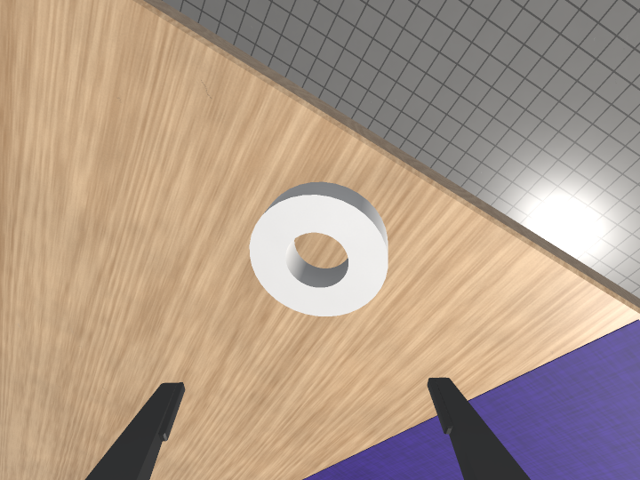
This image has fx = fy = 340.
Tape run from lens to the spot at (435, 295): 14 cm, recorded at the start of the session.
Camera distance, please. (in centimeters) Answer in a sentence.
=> The camera depth at the spot at (435, 295) is 14 centimeters.
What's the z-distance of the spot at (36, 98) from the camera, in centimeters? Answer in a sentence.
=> The range from the camera to the spot at (36, 98) is 13 centimeters.
